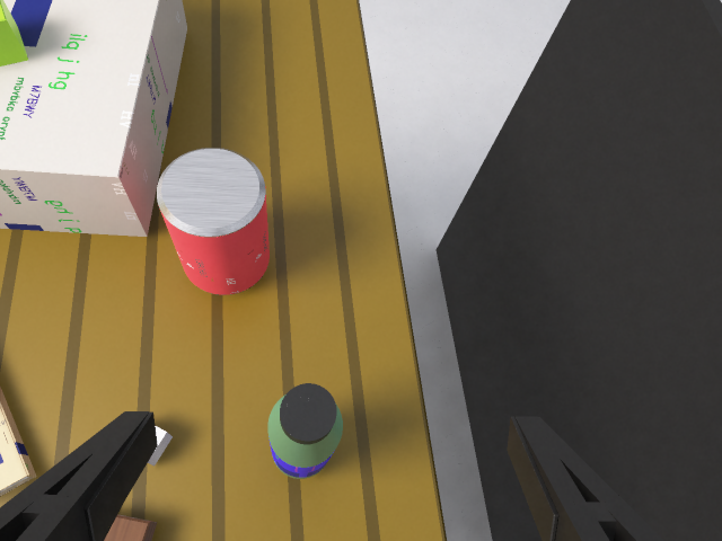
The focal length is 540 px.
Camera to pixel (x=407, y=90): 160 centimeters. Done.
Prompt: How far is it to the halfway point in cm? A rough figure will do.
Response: That comes to 80 centimeters.

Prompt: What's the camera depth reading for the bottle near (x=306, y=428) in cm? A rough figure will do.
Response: The distance from the camera to the bottle near (x=306, y=428) is 28 centimeters.

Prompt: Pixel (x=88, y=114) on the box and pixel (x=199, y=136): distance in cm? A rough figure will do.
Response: A straight line from pixel (x=88, y=114) on the box to pixel (x=199, y=136) would be 12 centimeters long.

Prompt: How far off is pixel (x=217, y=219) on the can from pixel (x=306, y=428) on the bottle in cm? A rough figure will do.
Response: Measured in 3D, the distance from pixel (x=306, y=428) on the bottle to pixel (x=217, y=219) on the can is 16 centimeters.

